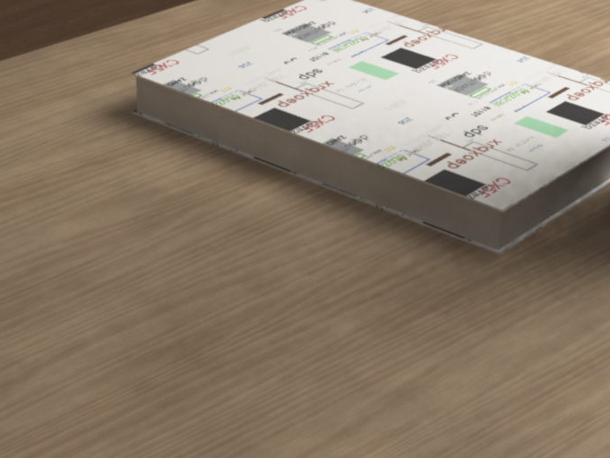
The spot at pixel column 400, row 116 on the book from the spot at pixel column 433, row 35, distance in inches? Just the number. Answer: 4.2
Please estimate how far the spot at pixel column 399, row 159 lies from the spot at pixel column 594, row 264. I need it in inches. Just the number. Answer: 4.1
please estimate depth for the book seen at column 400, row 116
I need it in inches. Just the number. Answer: 35.1
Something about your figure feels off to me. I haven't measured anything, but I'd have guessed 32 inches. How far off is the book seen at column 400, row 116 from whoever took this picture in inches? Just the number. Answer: 35.1
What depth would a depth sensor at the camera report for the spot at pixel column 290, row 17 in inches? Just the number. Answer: 39.5
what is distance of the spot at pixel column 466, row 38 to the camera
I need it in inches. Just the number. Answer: 38.6
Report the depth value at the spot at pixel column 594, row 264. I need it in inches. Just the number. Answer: 31.9
